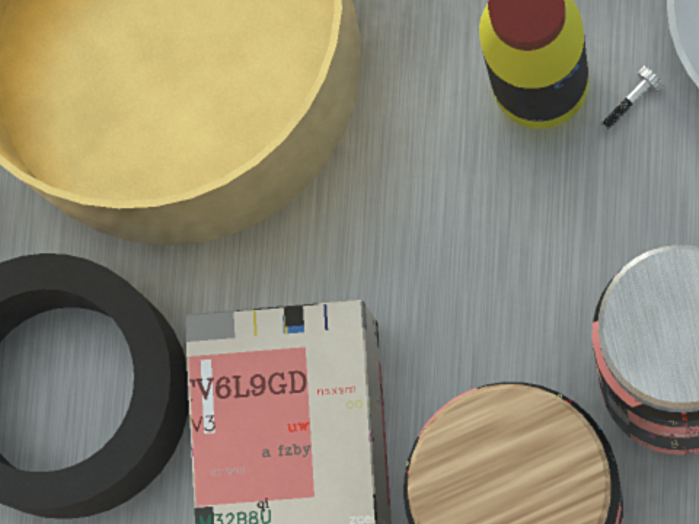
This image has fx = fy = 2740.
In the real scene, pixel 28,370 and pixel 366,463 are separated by 0.17 metres, point to point.
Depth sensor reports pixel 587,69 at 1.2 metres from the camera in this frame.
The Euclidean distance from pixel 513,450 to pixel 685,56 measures 0.21 metres.
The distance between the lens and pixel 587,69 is 1.2 metres.
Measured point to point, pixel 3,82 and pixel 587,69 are 0.27 metres apart.
